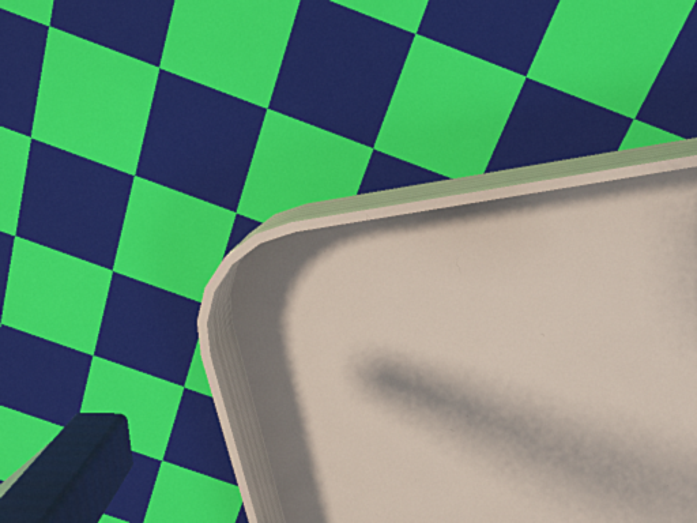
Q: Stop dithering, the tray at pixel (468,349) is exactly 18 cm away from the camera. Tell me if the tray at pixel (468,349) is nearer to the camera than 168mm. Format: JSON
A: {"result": false}
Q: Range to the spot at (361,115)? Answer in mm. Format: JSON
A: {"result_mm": 163}
